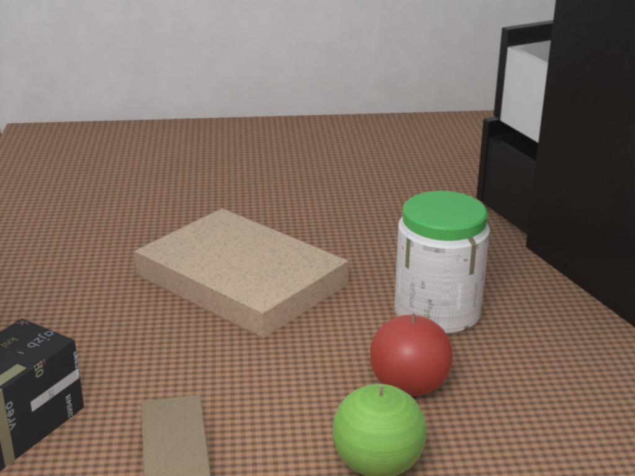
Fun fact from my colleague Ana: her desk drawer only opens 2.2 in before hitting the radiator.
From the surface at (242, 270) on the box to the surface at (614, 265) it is 15.1 in.
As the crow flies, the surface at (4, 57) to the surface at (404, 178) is 23.9 in.
